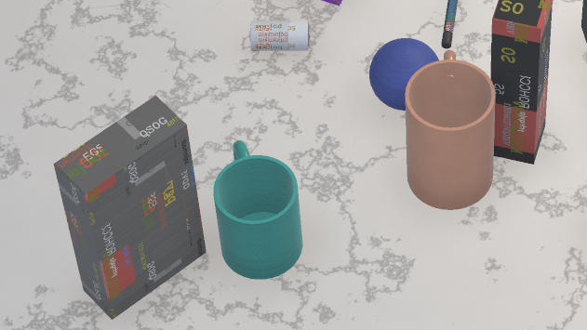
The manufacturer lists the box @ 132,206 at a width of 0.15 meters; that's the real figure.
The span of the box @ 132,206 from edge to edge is 0.15 meters.
